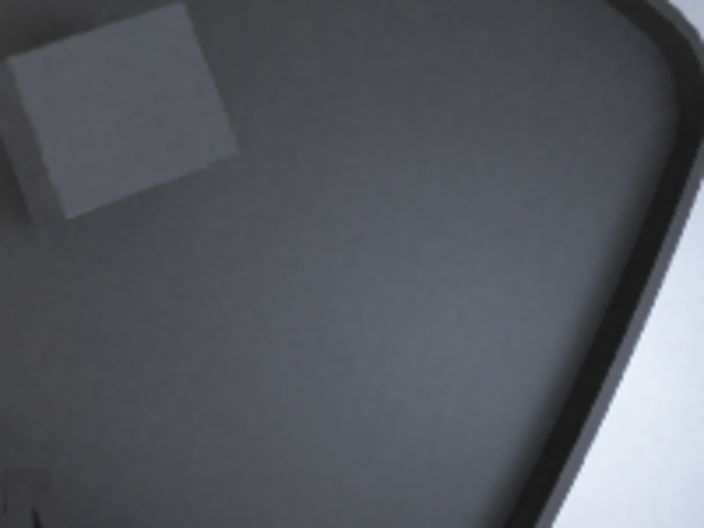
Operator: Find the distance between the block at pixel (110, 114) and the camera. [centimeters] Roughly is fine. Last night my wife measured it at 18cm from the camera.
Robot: 18
